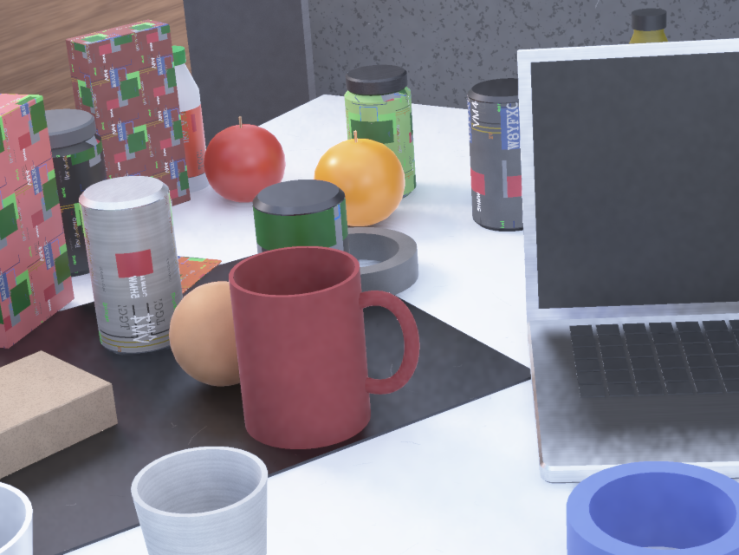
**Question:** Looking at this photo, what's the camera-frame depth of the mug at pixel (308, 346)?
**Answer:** 92.3 centimeters.

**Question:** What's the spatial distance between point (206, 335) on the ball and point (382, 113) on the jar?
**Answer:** 40.8 centimeters.

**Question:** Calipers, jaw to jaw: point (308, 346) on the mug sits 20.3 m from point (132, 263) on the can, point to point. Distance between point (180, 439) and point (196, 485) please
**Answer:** 20.9 centimeters.

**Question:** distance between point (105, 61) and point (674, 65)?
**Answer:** 53.2 centimeters.

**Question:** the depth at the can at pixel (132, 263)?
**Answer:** 106.5 centimeters.

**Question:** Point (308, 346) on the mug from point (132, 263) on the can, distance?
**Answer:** I think there's been a mix-up: it looks like 20.3 centimeters, not 20.3 m.

